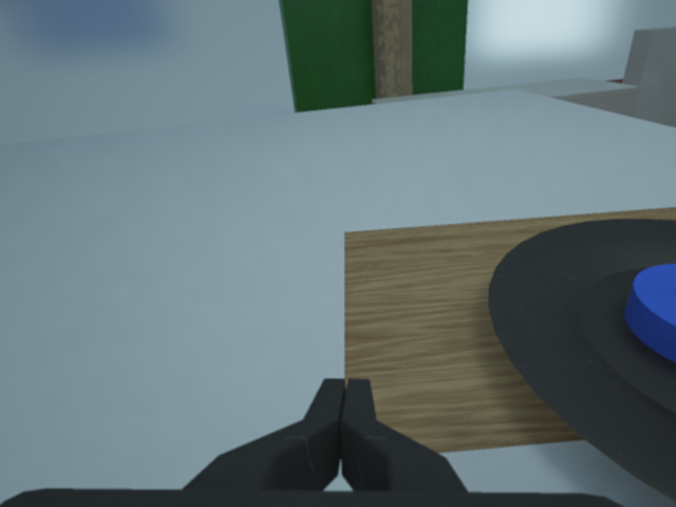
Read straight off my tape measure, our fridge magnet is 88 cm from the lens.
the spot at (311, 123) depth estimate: 73 cm.
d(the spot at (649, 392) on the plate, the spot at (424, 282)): 13 cm.
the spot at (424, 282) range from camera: 27 cm.
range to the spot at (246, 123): 77 cm.
